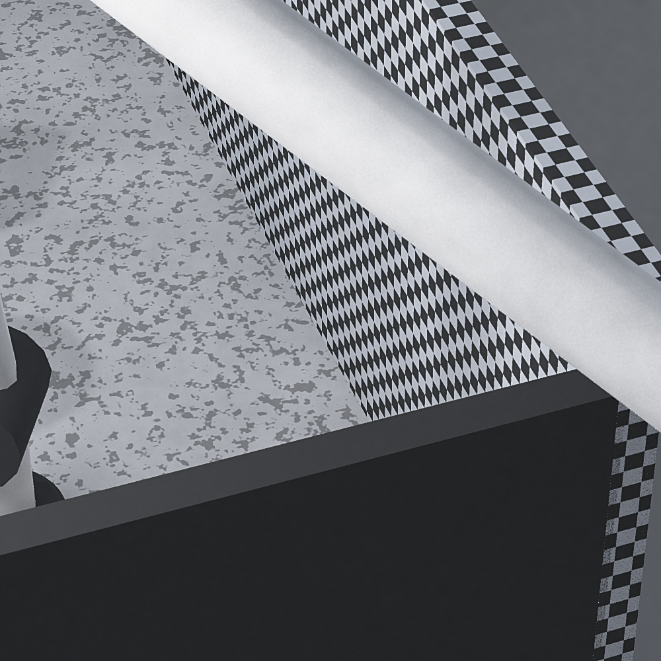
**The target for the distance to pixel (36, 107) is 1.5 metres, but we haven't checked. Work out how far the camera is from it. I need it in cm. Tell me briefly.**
About 157.9 centimeters.

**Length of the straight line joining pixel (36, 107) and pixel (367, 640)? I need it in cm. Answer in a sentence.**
I'd say 63.6 centimeters.

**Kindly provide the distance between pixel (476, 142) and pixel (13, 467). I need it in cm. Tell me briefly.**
Close to 27.8 centimeters.

